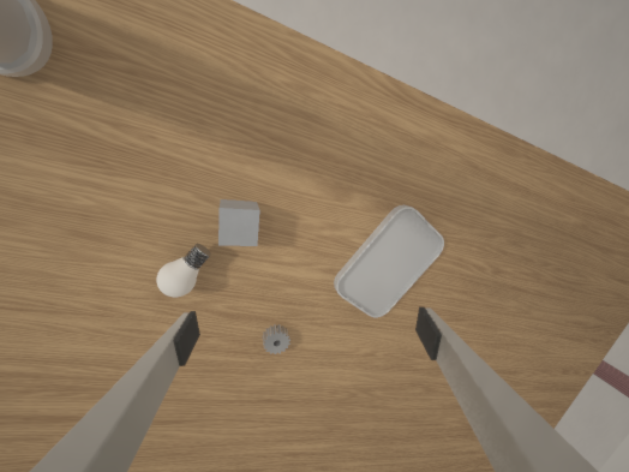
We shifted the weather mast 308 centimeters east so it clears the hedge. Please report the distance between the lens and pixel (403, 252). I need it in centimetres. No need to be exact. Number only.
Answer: 51
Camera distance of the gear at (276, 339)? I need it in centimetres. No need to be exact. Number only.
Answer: 47
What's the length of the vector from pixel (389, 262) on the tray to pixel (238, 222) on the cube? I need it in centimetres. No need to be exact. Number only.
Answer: 27
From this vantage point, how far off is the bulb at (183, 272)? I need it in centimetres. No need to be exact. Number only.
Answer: 37
